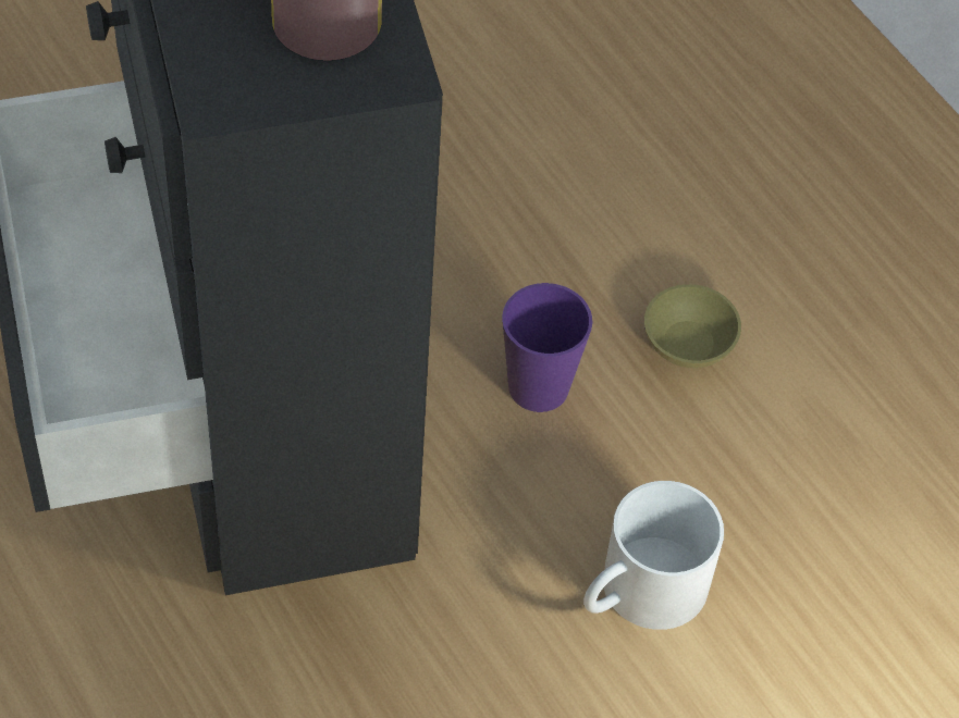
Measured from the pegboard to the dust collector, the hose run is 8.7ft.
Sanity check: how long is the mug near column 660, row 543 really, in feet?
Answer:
0.4
